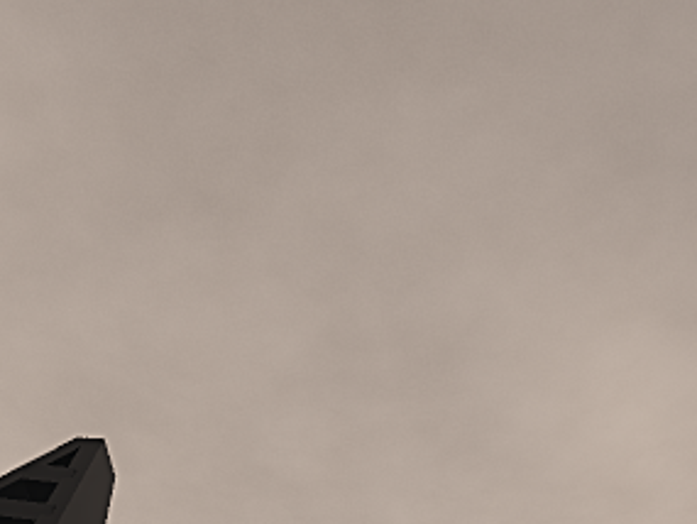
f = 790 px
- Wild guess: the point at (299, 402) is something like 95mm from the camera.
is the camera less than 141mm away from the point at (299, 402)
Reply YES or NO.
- NO
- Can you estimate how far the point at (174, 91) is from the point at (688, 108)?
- roughly 144mm
